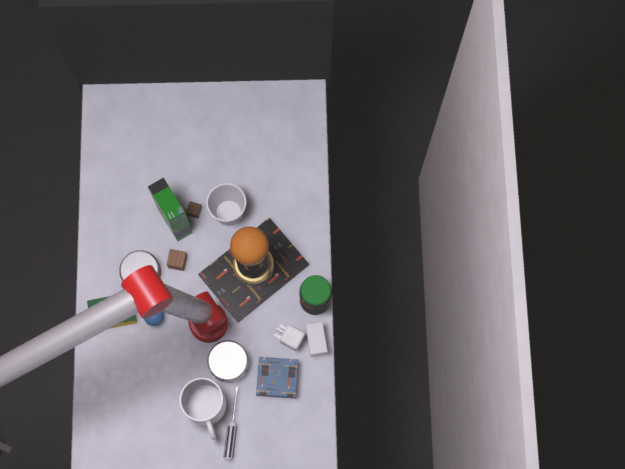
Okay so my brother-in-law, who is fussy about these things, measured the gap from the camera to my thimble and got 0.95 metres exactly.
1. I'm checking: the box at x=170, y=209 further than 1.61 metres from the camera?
Yes.
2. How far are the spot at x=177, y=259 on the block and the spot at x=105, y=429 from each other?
0.38 metres.
